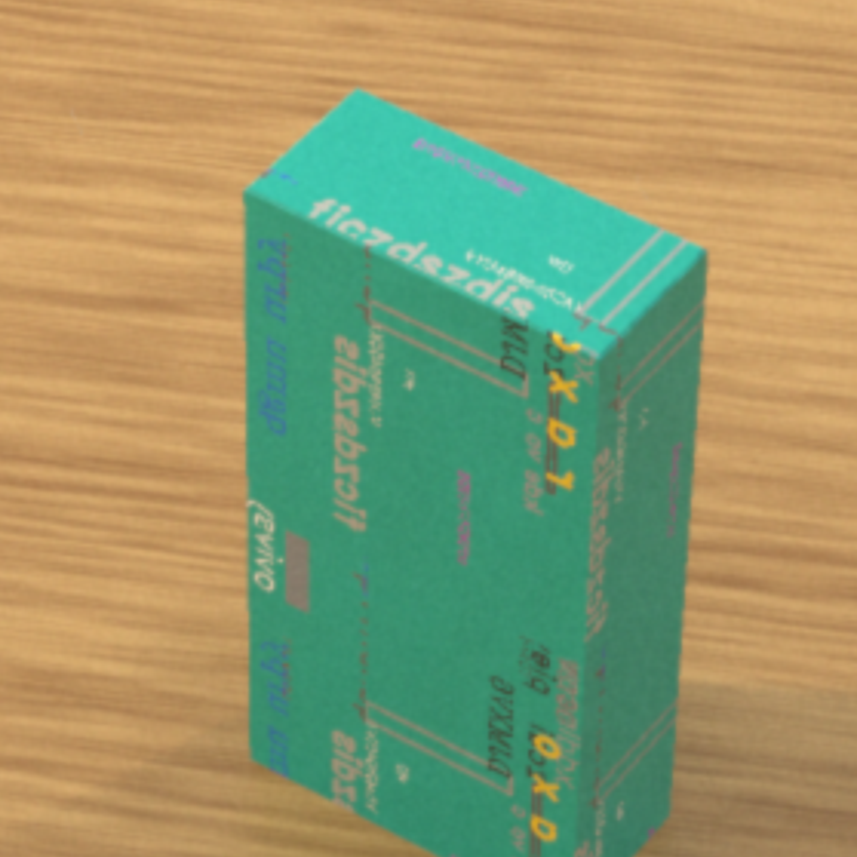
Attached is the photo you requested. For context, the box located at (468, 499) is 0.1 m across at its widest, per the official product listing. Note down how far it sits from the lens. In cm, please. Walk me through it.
Actual size ≈ 10.0 cm (your figure)
Edges: (248, 492), (689, 522)
Size in the image = sqrt((689 - 248)^2 + (522 - 492)^2) = 442 px
Focal length ≈ 5500 px
Distance from the camera = focal length * actual size / size in the image = 5500 * 10.0 / 442 = 124.4 cm
